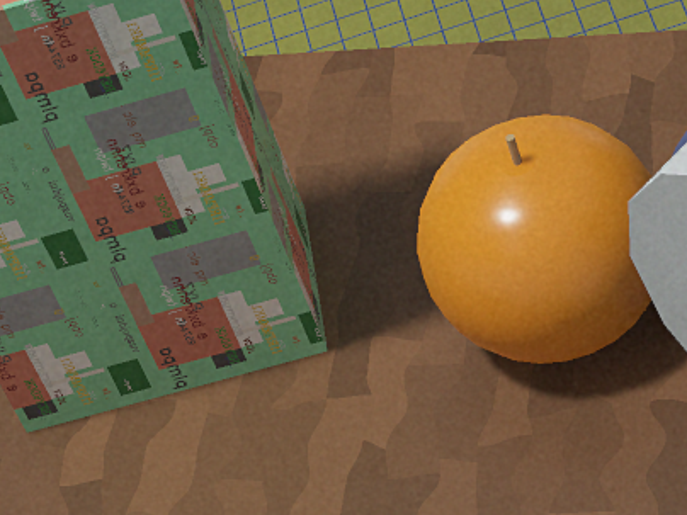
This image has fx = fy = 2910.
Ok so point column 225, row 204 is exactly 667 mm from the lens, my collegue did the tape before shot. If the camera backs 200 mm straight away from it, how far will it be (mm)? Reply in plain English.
Going by the figure you gave, it's 867 mm.
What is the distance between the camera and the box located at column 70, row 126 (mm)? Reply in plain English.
Relative to the camera, the box located at column 70, row 126 sits at a depth of 643 mm.
